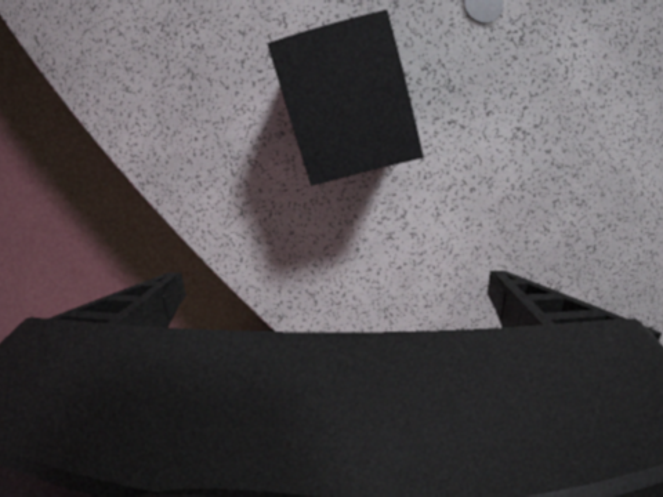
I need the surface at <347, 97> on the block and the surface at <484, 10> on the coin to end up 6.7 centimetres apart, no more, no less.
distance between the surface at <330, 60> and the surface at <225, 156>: 11.1 centimetres
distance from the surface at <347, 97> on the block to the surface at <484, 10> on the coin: 10.9 centimetres
